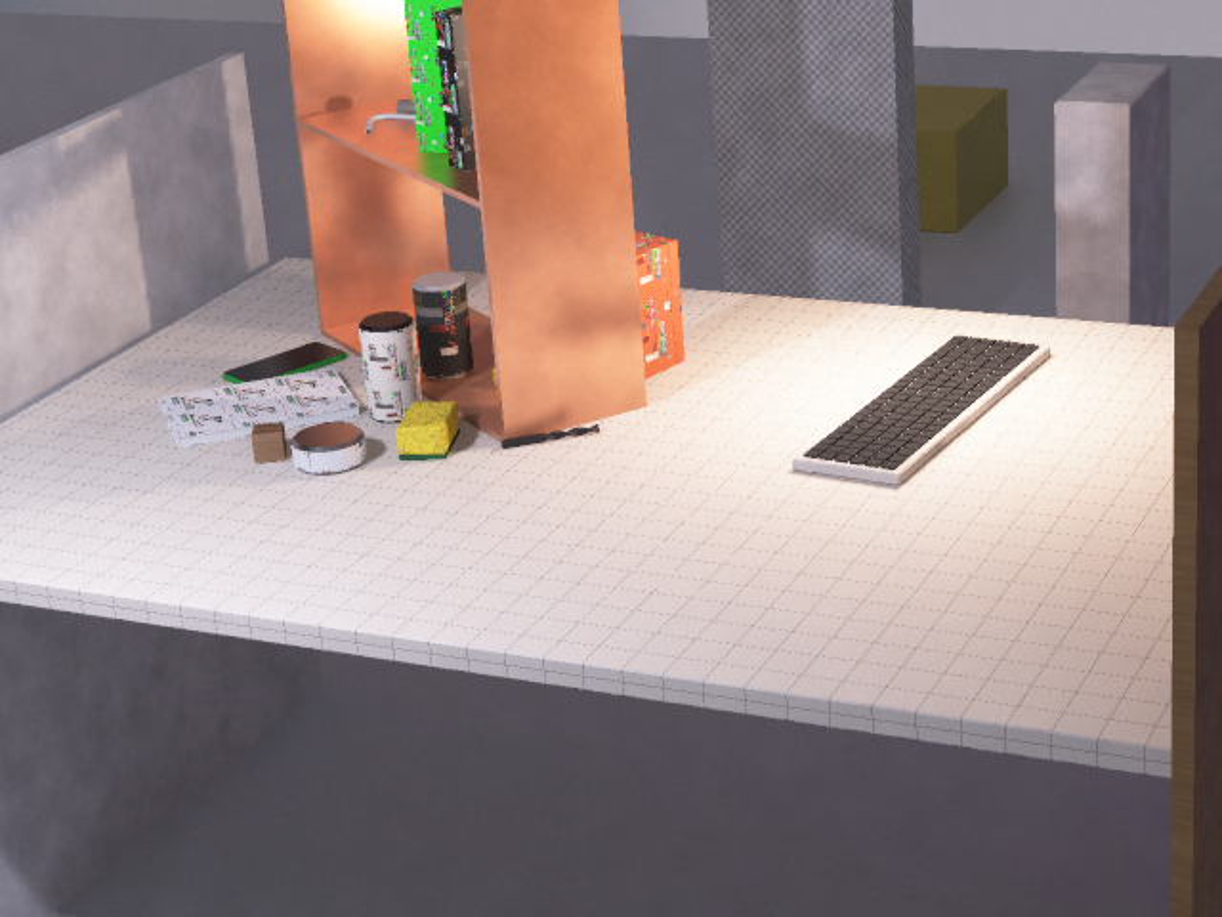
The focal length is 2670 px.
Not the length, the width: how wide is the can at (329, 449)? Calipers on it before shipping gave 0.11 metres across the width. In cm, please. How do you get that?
Physical size: about 11.0 cm (given)
So the width is 11.0 cm.
